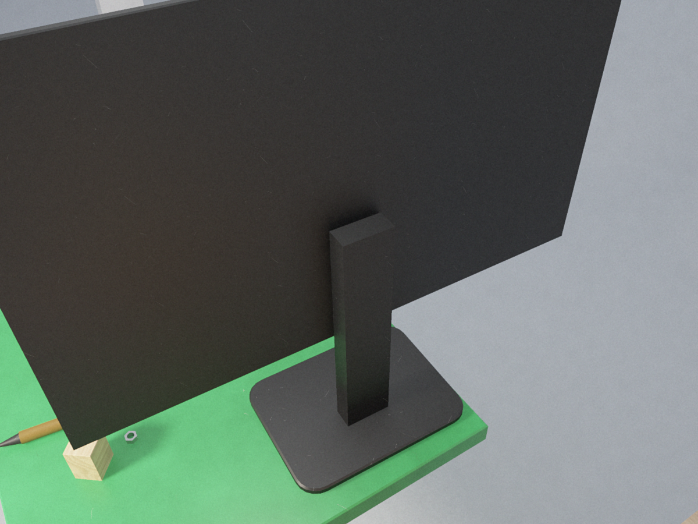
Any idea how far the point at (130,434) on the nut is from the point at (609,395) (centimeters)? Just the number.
117.4

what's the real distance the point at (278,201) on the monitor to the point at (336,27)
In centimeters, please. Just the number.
14.6

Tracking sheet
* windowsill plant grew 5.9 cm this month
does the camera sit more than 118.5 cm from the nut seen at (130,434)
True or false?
false

